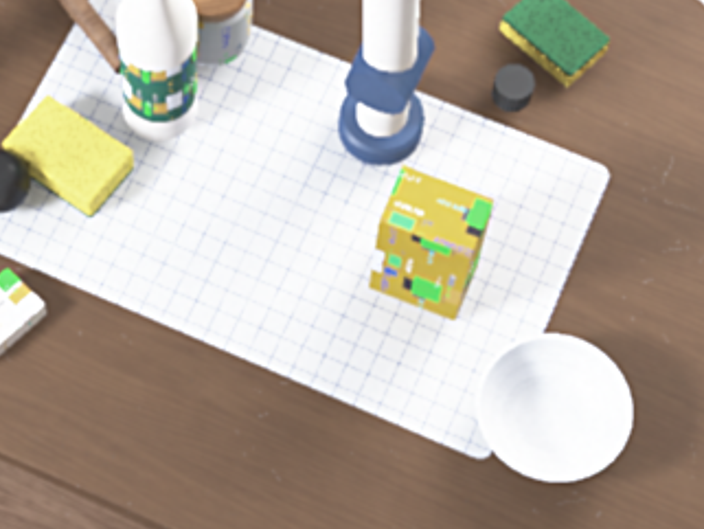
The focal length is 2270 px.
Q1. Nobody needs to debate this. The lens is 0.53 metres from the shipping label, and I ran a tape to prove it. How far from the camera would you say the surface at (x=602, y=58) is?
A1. It's 2.39 metres away.

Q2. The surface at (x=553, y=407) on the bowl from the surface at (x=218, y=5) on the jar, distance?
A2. It's about 0.52 metres.

